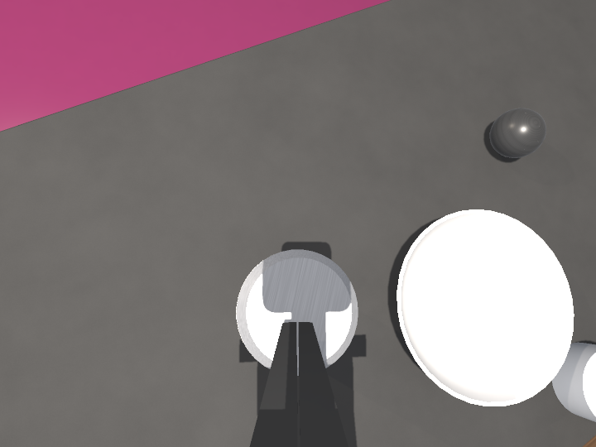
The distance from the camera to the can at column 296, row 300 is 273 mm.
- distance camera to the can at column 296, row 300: 273 mm
